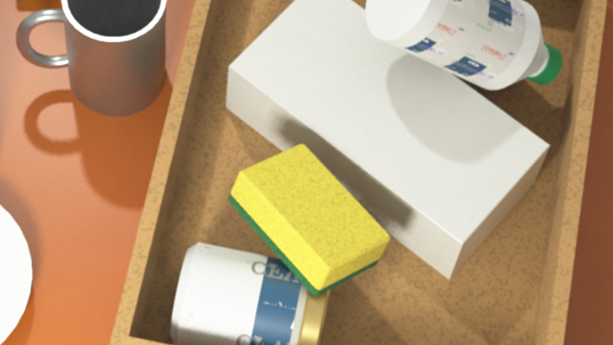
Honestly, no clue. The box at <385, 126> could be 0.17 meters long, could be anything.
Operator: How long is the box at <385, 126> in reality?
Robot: 0.22 meters
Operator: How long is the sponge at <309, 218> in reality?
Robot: 0.1 meters
